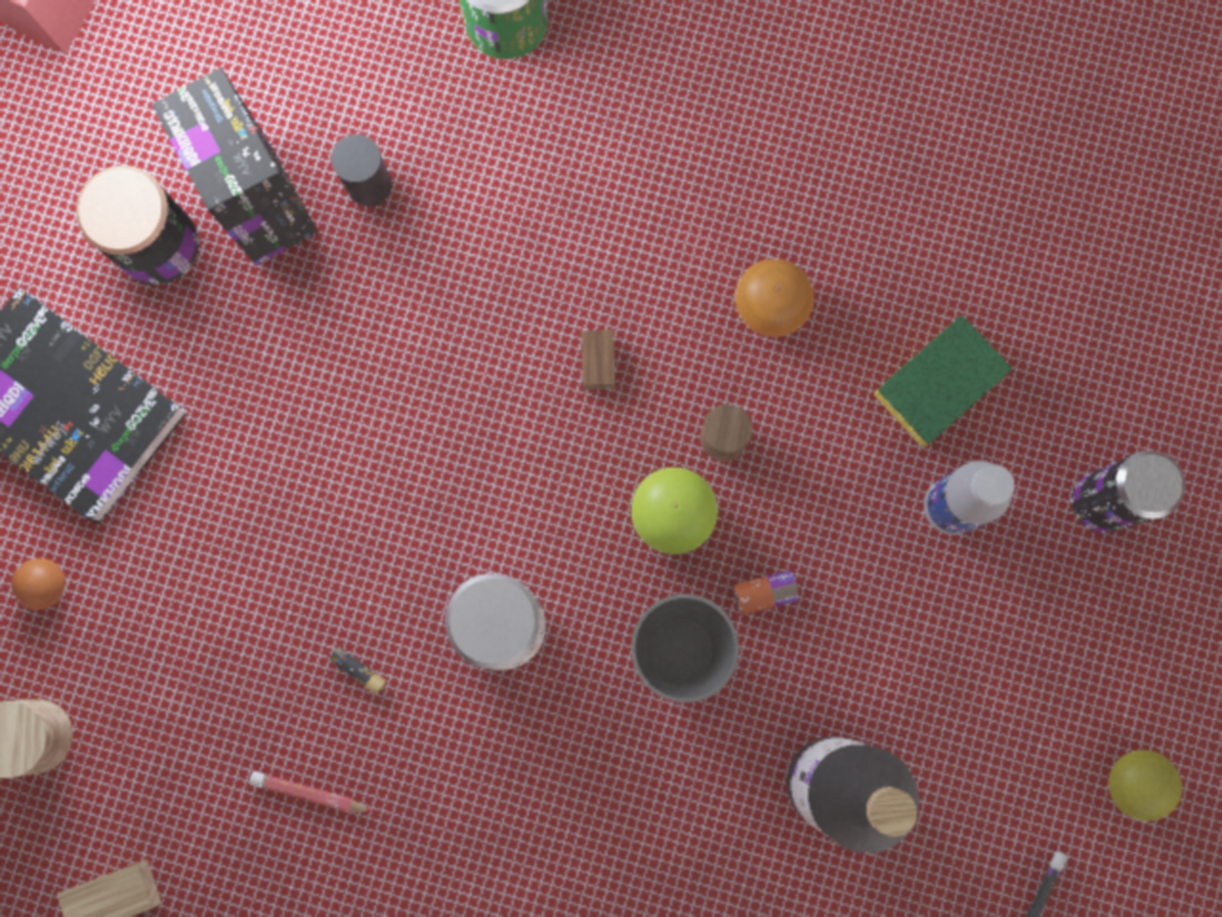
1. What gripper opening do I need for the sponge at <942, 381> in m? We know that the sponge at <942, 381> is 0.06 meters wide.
0.06 meters
